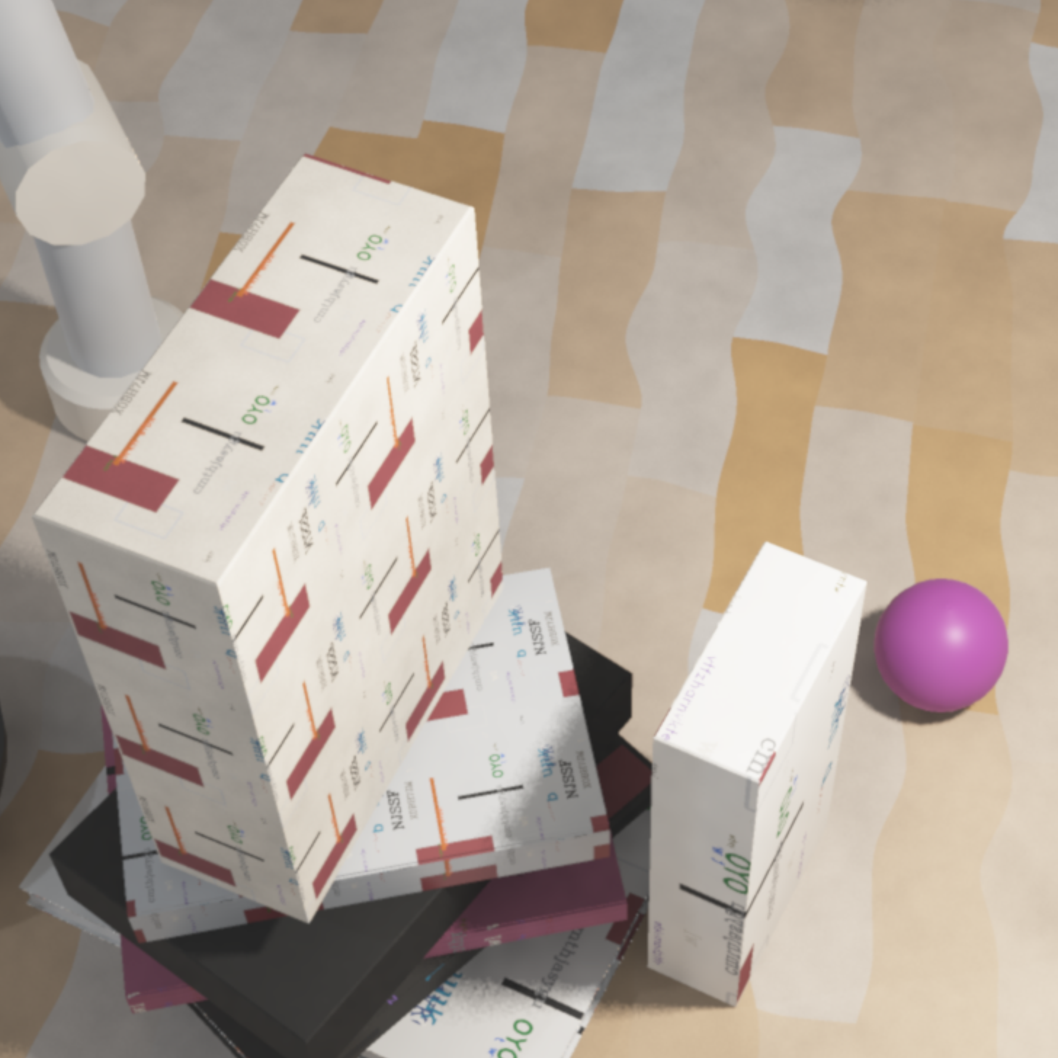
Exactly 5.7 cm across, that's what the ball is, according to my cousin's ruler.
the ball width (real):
5.7 cm
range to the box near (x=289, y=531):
64.2 cm
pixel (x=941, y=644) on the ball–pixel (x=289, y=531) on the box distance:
36.3 cm
